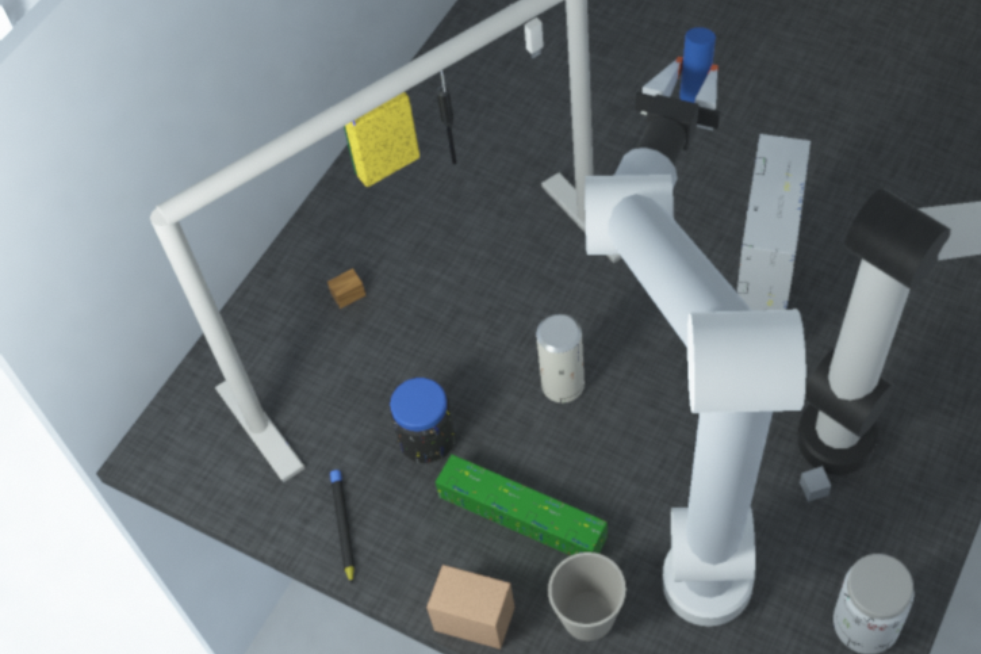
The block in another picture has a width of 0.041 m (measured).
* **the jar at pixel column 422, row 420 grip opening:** 0.07 m
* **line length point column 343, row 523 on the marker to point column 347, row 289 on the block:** 0.32 m
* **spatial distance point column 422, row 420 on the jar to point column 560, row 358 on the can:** 0.18 m
